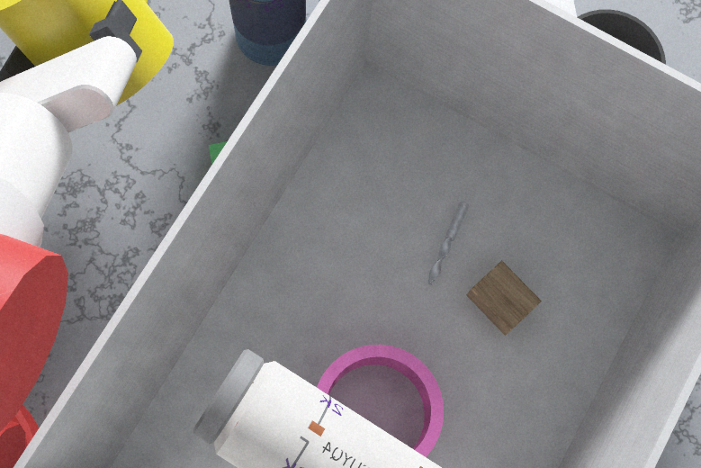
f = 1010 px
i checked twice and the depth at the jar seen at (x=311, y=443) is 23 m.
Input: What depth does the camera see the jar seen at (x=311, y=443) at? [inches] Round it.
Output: Roughly 23 inches. The 23 m figure must have the wrong number or unit.
